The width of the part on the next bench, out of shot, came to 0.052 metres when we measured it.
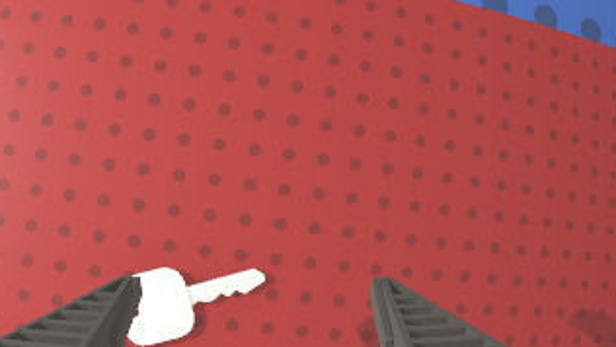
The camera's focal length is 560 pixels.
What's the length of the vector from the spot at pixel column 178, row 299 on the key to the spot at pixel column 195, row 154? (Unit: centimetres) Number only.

5.5

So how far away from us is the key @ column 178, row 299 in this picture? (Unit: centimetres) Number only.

20.3

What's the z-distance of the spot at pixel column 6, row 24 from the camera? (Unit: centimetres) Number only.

19.9

